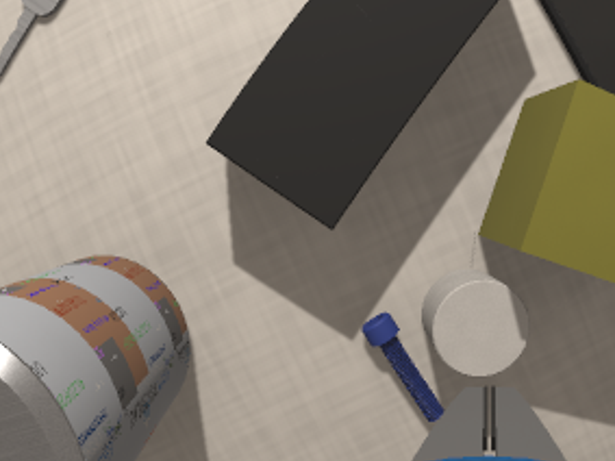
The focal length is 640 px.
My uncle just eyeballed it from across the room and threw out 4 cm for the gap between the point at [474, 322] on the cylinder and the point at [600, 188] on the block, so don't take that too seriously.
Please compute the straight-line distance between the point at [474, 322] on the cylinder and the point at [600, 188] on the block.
6.4 cm.
